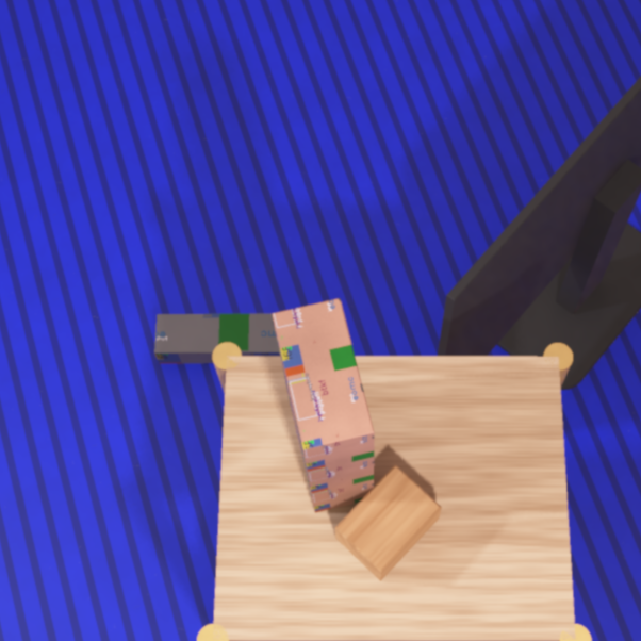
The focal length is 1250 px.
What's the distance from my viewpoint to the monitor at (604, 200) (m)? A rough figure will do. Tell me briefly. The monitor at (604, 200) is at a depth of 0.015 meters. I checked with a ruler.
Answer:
About 1.18 meters, going by the photo. Is 0.015 meters a typo?
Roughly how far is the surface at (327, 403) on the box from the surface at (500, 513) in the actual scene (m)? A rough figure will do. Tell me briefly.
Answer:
0.21 meters
